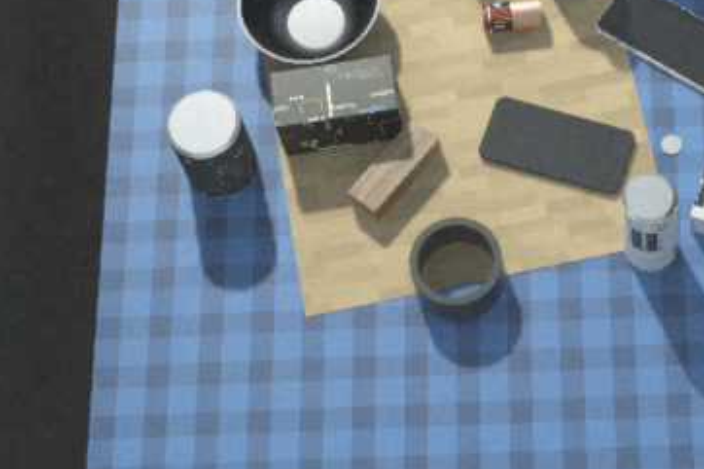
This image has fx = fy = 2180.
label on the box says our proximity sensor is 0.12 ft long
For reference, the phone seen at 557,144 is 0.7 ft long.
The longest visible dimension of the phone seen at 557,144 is 0.7 ft.
